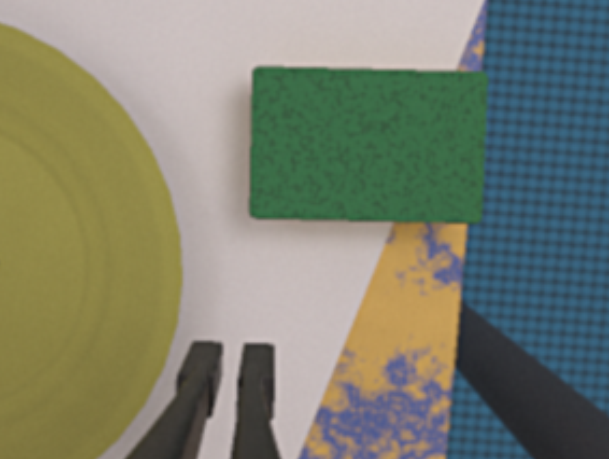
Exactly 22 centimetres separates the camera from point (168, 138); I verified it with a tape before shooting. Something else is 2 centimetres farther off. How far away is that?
24 centimetres
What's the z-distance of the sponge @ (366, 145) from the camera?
20 centimetres
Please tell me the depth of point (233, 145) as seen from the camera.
22.3 centimetres
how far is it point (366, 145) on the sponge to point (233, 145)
6.2 centimetres
